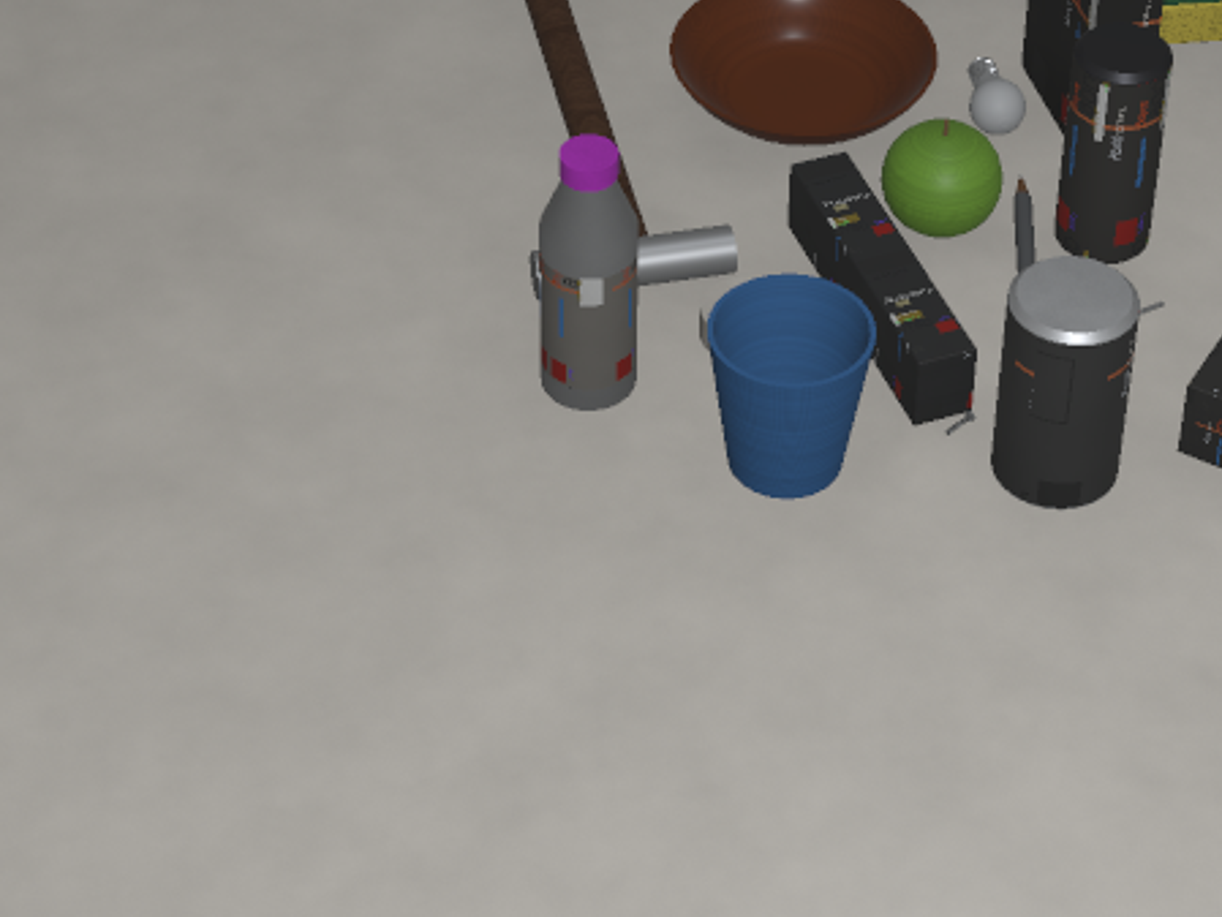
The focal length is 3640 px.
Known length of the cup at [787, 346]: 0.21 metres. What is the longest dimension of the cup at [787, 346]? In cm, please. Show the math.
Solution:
Real size: about 21.0 cm (from the question)
No estimate is needed, so the answer is 21.0 cm.
